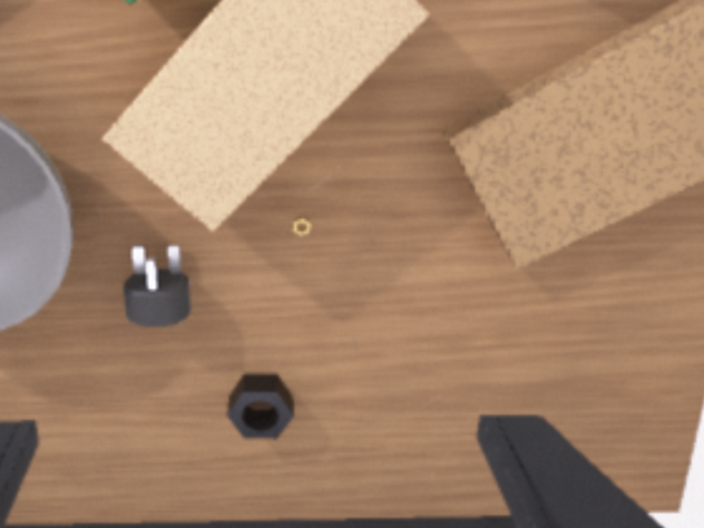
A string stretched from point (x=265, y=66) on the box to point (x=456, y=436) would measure 30.5 cm.
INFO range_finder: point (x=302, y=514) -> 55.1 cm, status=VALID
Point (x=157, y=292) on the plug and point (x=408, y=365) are 18.7 cm apart.
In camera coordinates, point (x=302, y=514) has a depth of 55.1 cm.
